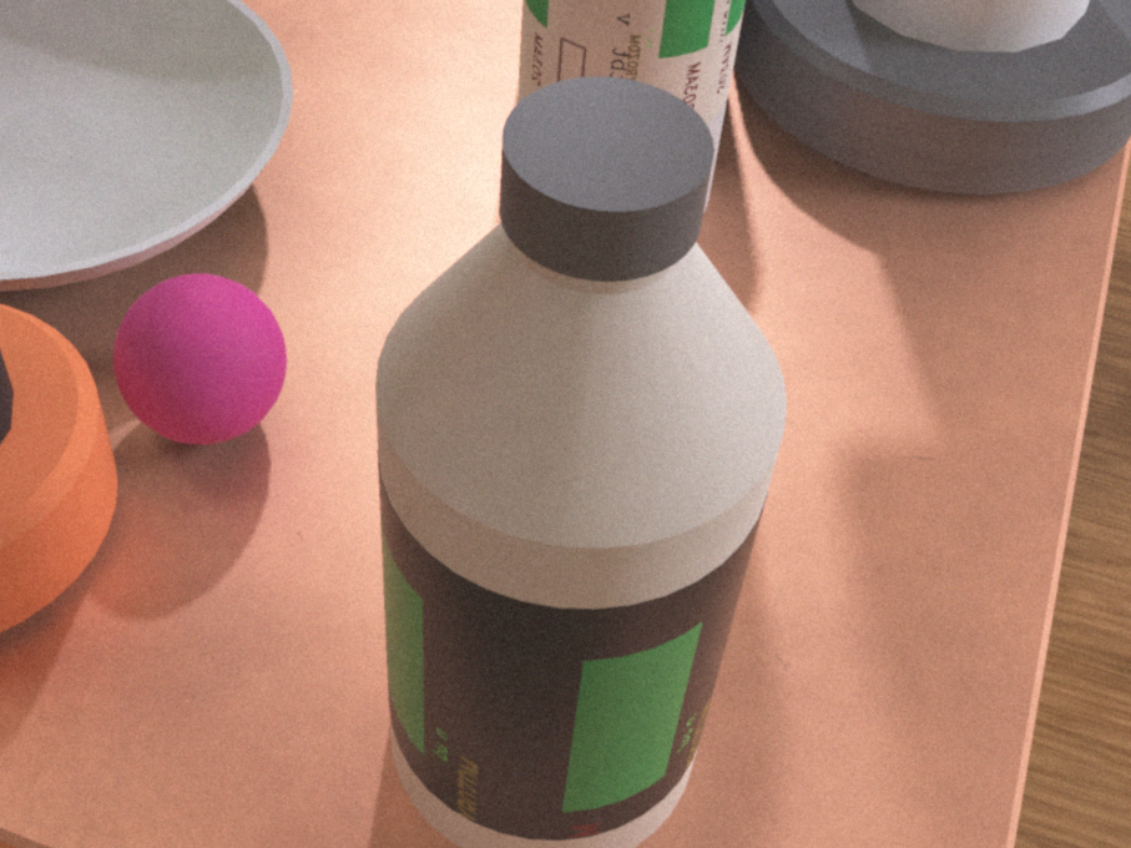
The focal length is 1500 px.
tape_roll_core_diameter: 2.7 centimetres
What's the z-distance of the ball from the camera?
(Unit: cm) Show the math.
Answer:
Actual span: about 4.2 cm
Edges: (112, 358), (286, 358)
Span in the image = 286 - 112 = 174 px
Distance from the camera = focal length * actual span / span in the image = 1500 * 4.2 / 174 = 36.2 cm
